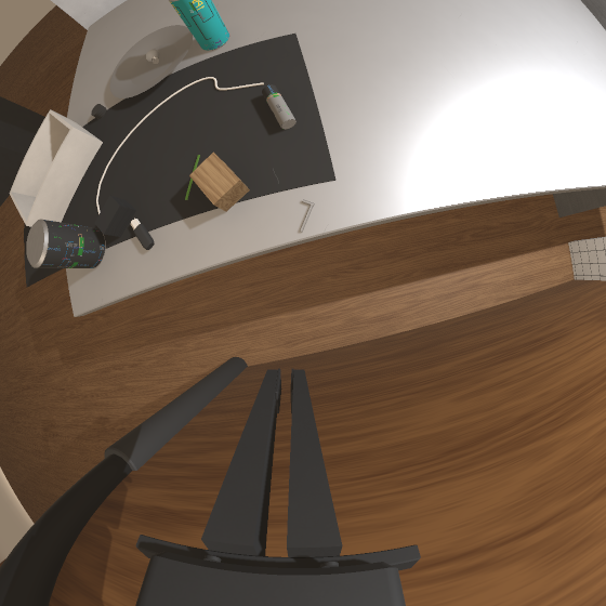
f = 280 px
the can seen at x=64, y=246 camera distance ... 27.7 centimetres
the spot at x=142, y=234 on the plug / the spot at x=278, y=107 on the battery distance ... 24.9 centimetres
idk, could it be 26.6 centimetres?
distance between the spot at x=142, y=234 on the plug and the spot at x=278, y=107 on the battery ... 24.9 centimetres
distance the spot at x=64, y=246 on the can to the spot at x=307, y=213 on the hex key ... 33 centimetres
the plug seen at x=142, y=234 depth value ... 34 centimetres
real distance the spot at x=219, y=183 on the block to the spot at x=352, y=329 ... 77 centimetres
